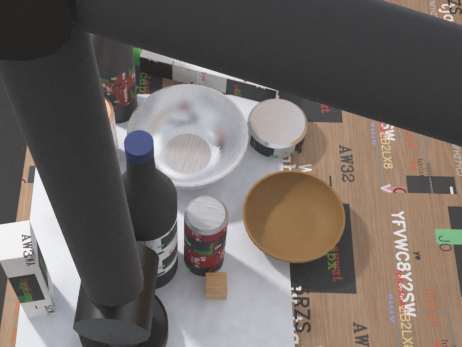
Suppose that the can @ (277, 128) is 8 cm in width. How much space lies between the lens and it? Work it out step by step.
Real size ≈ 8.0 cm (given)
Edge pixels: (248, 128), (307, 128)
Apparent size = 307 - 248 = 59 px
Focal length ≈ 800 px
Depth = focal length * real size / apparent size = 800 * 8.0 / 59 = 108.5 cm
